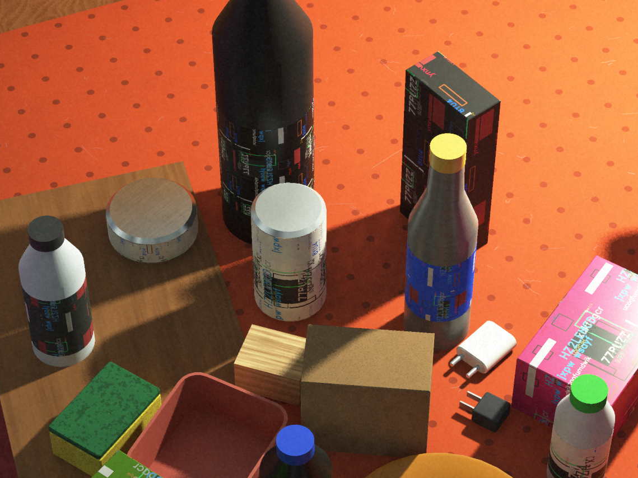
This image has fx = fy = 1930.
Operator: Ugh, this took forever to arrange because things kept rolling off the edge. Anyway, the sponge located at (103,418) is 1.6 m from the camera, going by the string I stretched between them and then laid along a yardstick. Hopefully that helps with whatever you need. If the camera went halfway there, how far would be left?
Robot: 0.8 m
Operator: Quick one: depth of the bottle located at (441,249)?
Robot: ~1.6 m
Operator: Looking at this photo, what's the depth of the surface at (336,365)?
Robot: ~1.6 m
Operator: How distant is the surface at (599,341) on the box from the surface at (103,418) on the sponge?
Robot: ~0.4 m
